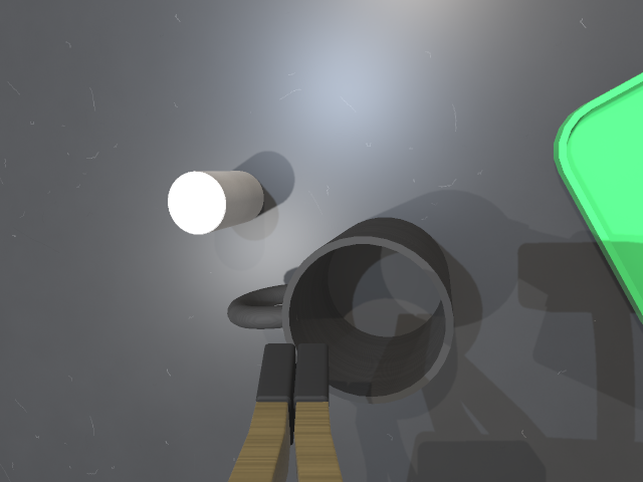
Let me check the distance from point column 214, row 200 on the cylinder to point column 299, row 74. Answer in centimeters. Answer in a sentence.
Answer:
A straight line from point column 214, row 200 on the cylinder to point column 299, row 74 would be 8.7 cm long.
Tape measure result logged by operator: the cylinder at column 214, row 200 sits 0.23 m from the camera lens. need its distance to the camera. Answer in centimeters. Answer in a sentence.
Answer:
Seen from the camera, the cylinder at column 214, row 200 lies at a depth of 23 cm.
